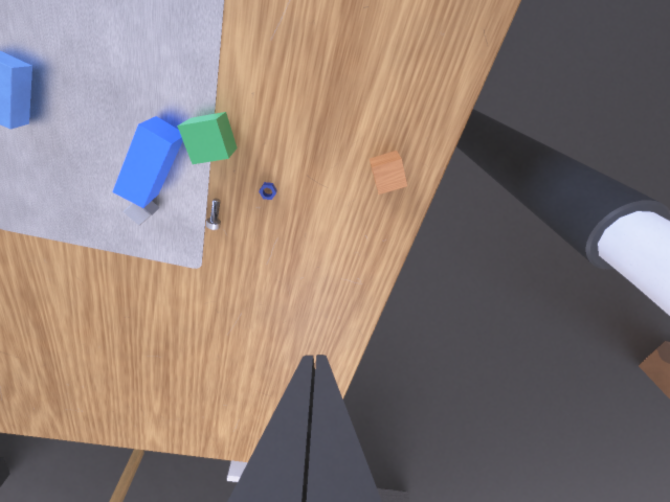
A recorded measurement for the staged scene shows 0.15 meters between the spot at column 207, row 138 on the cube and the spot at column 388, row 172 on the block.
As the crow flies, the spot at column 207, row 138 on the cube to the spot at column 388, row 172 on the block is 0.15 meters.
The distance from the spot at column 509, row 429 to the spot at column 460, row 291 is 0.942 meters.
